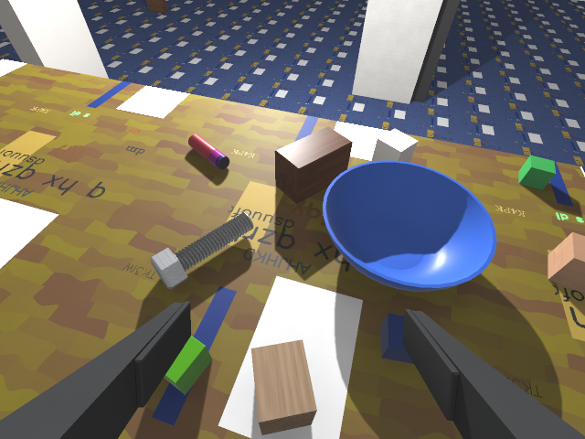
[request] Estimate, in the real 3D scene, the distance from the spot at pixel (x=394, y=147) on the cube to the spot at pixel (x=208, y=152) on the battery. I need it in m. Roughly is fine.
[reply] 0.22 m
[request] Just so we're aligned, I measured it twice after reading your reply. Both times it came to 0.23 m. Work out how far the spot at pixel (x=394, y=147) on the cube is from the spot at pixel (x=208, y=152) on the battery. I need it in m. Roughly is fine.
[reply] 0.23 m
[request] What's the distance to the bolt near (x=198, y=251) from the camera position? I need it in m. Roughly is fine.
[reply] 0.29 m
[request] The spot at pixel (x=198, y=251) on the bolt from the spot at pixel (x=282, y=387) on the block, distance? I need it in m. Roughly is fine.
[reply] 0.15 m
